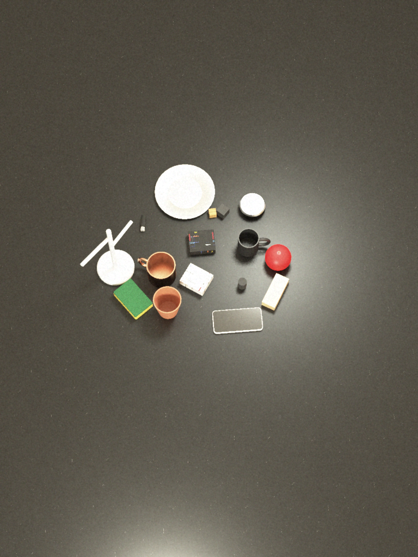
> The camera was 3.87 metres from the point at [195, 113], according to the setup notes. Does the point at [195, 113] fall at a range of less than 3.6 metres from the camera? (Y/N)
N
